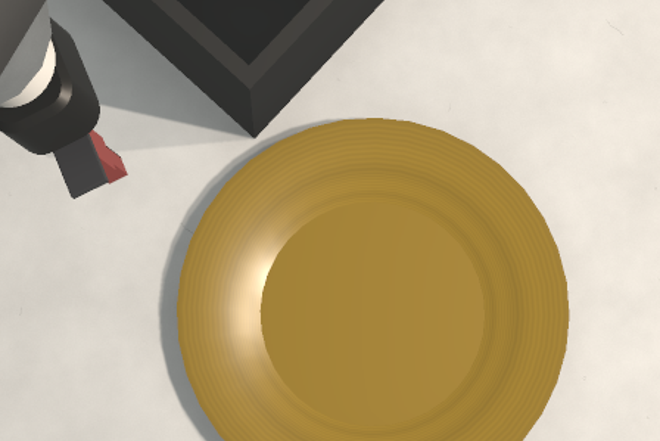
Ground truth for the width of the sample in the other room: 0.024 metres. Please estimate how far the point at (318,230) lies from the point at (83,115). 0.3 metres
